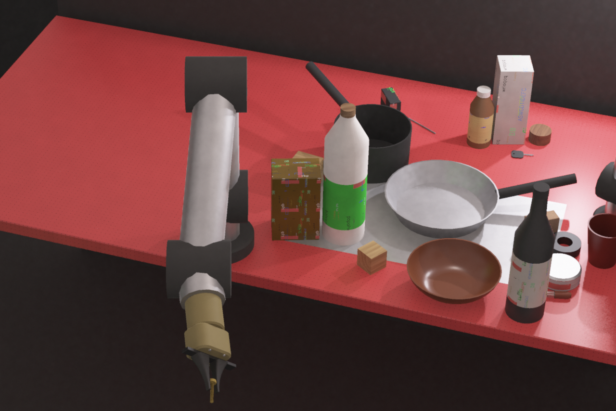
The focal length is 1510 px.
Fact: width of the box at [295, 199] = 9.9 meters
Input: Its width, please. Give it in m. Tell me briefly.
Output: 9.9 meters can't be right. It looks like about 0.1 meters.
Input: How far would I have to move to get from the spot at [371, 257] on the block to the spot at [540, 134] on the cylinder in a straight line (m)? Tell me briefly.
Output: Around 0.6 meters.
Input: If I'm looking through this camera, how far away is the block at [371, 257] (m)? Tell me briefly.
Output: I'd say 2.99 meters.
